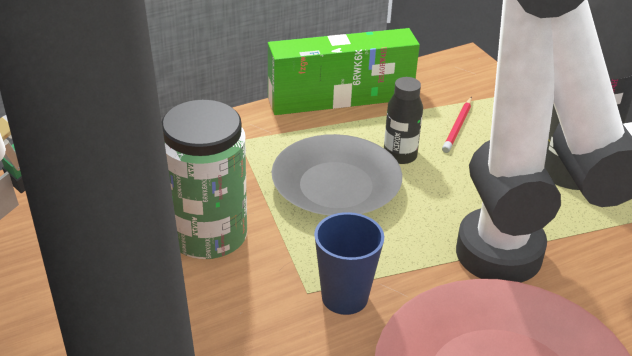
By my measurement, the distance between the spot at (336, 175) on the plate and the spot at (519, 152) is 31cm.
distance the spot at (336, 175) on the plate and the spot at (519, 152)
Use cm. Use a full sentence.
Going straight from the spot at (336, 175) on the plate to the spot at (519, 152) covers 31cm.
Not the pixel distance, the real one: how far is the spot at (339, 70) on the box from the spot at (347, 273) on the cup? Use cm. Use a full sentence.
The Euclidean distance from the spot at (339, 70) on the box to the spot at (347, 273) on the cup measures 42cm.
